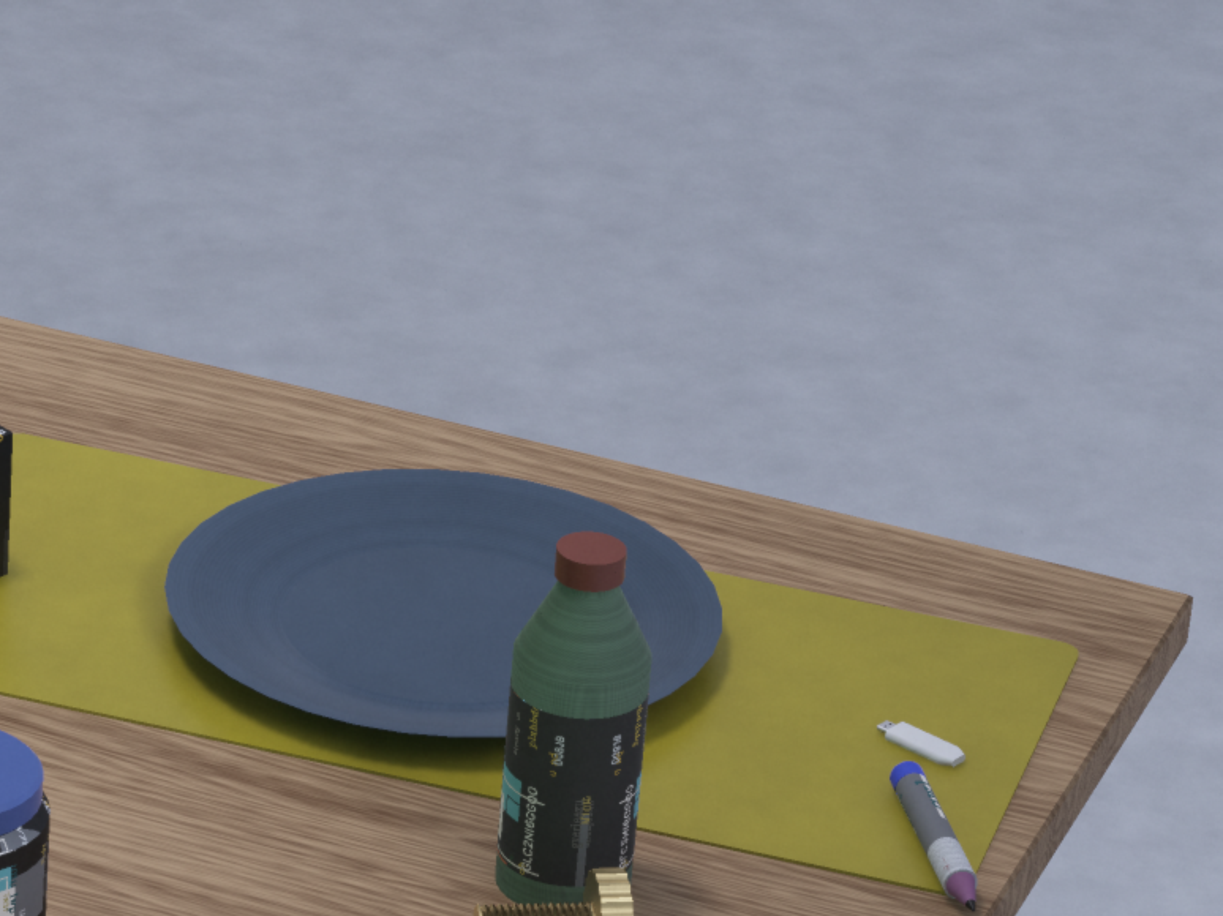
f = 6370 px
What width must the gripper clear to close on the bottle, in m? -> 0.06 m
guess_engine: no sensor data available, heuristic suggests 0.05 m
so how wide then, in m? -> 0.06 m
